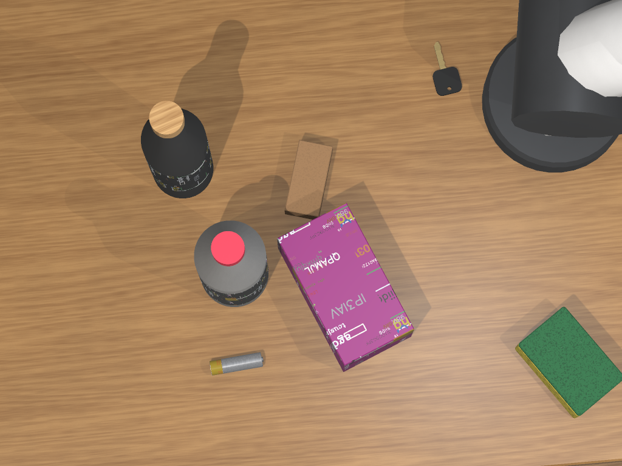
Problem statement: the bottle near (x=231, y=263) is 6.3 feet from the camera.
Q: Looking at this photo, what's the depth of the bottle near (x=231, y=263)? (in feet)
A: 6.3 feet
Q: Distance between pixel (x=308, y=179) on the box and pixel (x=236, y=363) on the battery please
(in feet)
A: 0.7 feet
